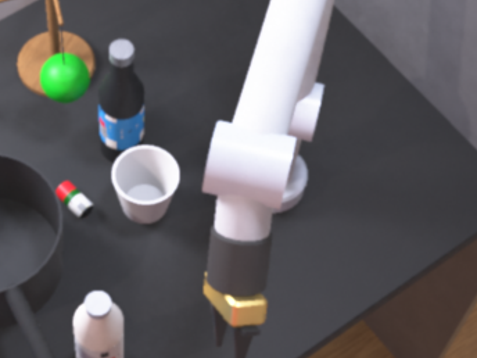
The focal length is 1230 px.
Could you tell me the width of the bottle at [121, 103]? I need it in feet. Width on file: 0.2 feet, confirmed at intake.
0.2 feet.

